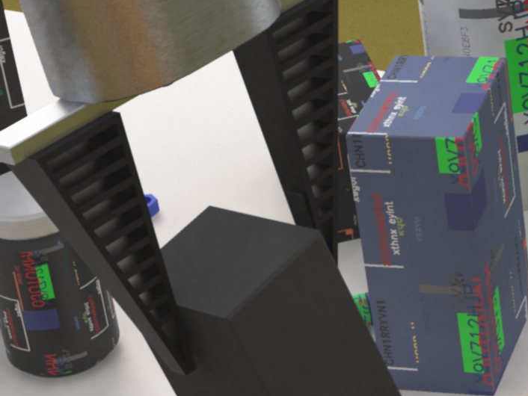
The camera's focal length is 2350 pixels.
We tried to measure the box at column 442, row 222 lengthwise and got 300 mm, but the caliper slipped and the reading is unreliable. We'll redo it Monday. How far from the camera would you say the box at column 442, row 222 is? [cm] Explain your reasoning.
Physical span ~ 18.0 cm
Edge pixels: (422, 56), (457, 393)
Span in pixels = sqrt((457 - 422)**2 + (393 - 56)**2) = 339 px
Distance from the camera = focal length * physical span / span in pixels = 2350 * 18.0 / 339 = 124.8 cm
